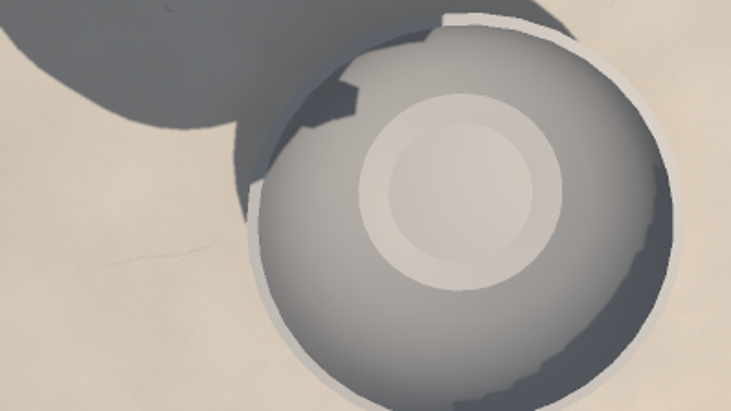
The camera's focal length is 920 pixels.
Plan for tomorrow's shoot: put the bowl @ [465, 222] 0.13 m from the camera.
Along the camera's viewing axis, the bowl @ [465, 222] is 0.288 m out.
